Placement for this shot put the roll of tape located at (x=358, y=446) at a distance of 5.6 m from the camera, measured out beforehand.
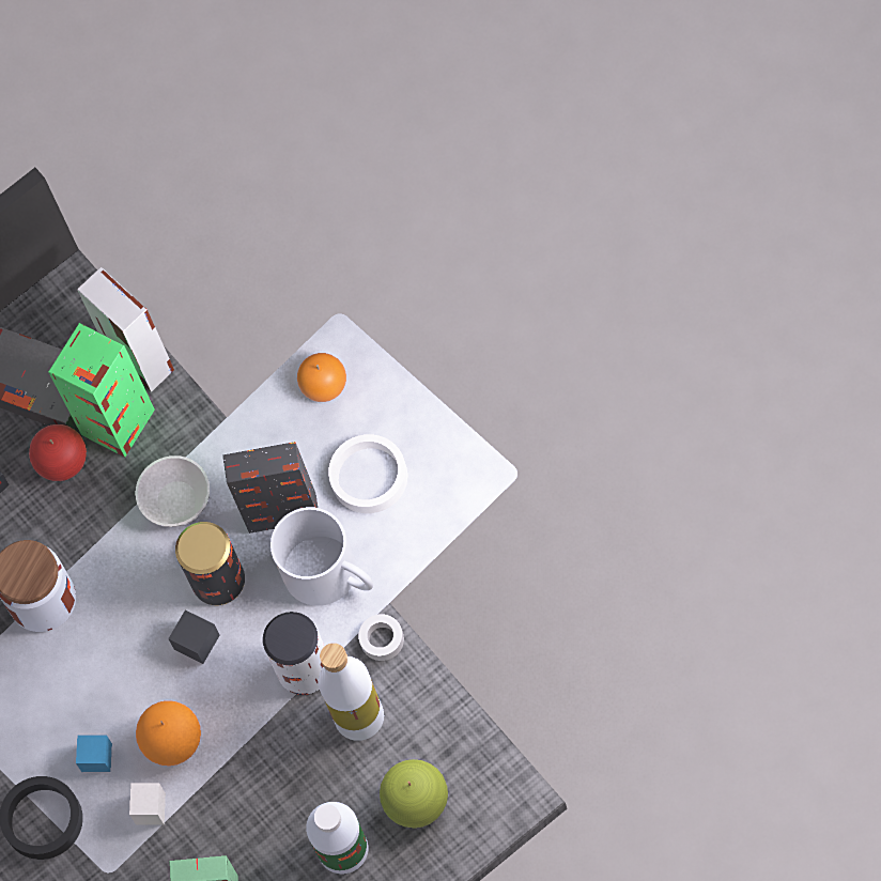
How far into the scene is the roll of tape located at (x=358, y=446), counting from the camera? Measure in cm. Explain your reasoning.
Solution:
Depth ≈ 560.0 cm (as stated)
Answer: 560.0 cm
